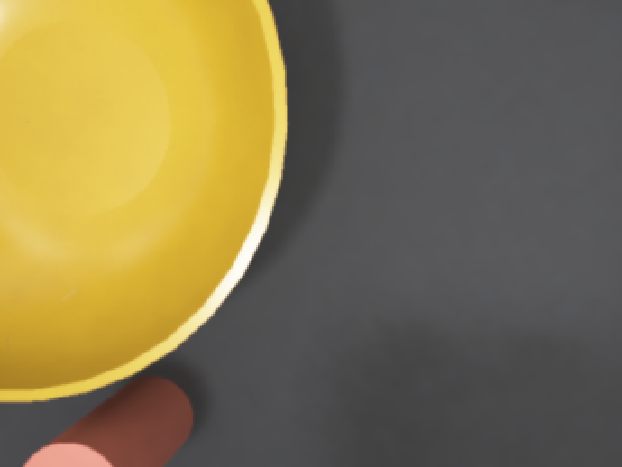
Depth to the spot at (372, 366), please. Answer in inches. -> 9.3 inches
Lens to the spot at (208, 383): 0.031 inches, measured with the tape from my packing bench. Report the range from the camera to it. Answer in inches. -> 0.031 inches can't be right. It looks like about 9.7 inches.
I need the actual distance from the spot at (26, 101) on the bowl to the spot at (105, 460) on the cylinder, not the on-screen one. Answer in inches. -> 4.7 inches
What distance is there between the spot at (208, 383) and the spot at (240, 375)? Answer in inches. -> 0.5 inches
